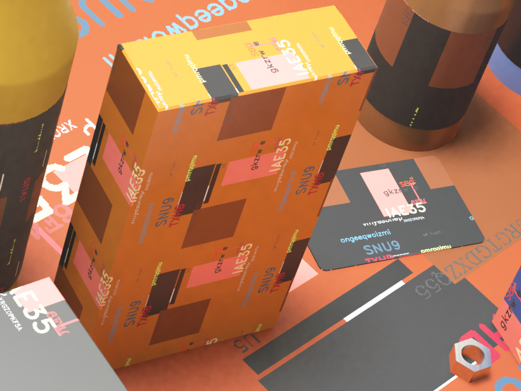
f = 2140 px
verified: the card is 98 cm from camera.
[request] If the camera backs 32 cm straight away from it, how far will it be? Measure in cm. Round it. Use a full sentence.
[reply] That comes to 130 cm.
